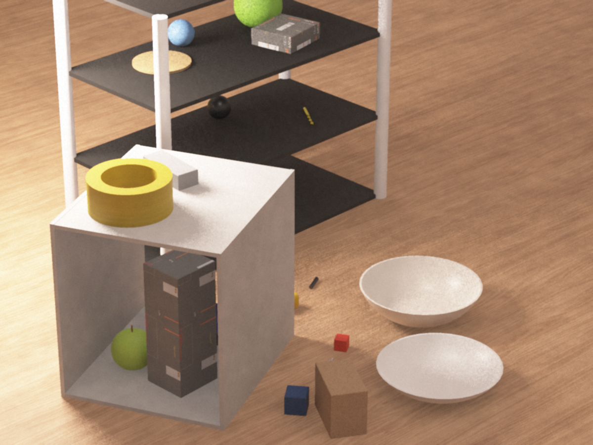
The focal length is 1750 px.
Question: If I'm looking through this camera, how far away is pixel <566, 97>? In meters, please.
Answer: Around 3.4m.

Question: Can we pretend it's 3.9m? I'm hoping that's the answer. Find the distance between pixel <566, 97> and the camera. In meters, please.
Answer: Around 3.4m.

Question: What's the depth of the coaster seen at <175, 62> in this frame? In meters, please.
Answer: Around 2.73m.

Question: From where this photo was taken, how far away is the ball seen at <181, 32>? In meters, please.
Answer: Around 2.77m.

